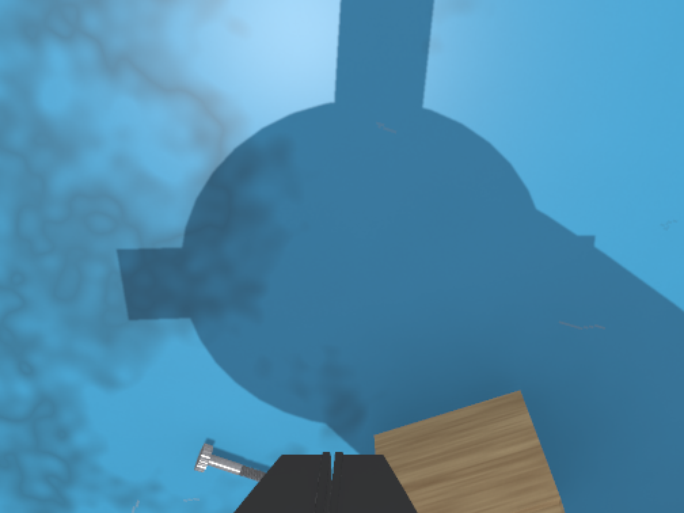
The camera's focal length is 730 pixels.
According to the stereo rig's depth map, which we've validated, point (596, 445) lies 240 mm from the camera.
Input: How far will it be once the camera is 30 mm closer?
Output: 210 mm
